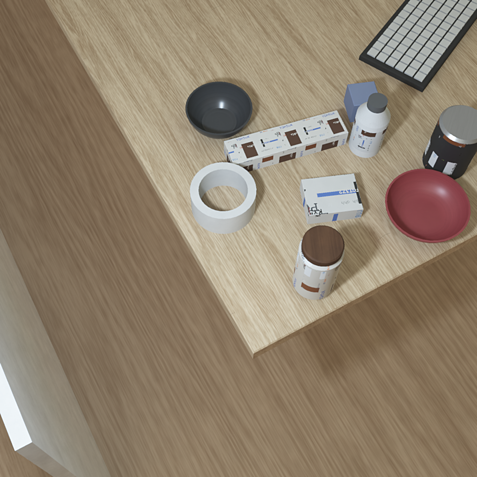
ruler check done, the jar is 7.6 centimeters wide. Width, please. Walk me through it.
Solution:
Physical size = 7.6 cm (your figure)
Answer: 7.6 cm
